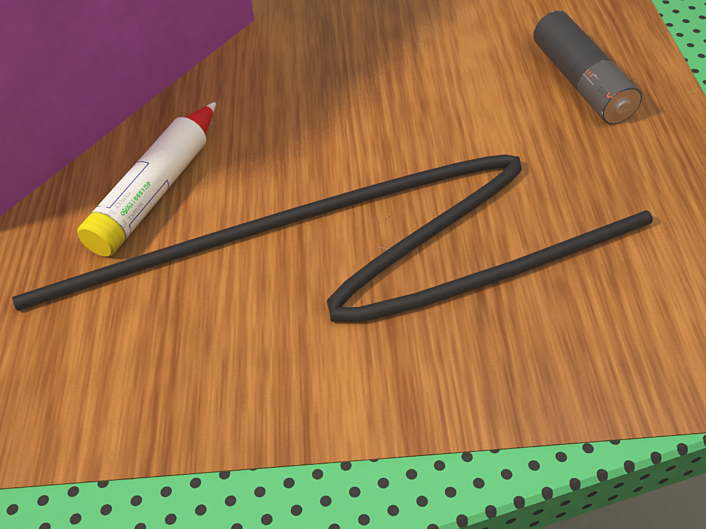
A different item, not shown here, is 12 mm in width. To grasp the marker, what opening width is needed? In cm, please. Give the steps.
Distance ≈ 35.3 cm
Edge pixels: (136, 162), (167, 189)
Size in pixels = √((167 − 136)² + (189 − 162)²) = 41 px
Focal length ≈ 800 px
Actual size = distance × size in pixels / focal length = 35.3 × 41 / 800 = 1.8 cm
